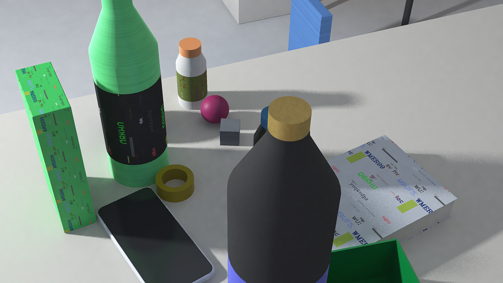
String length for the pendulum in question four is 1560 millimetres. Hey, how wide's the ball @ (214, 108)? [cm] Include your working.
Depth ≈ 88.2 cm
Endpoints: (203, 117), (225, 100)
Size in pixels = √((225 - 203)² + (117 - 100)²) = 28 px
Focal length ≈ 650 px
Real size = depth × size in pixels / focal length = 88.2 × 28 / 650 = 3.8 cm
